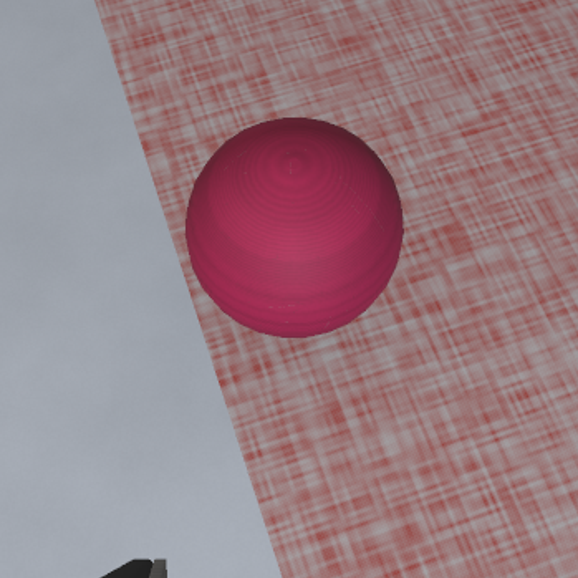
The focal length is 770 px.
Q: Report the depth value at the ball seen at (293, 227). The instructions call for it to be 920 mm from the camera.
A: About 176 mm
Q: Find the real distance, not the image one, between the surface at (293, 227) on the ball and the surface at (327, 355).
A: About 55 mm
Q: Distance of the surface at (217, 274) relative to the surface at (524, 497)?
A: About 99 mm
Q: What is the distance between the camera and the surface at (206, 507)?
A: About 199 mm
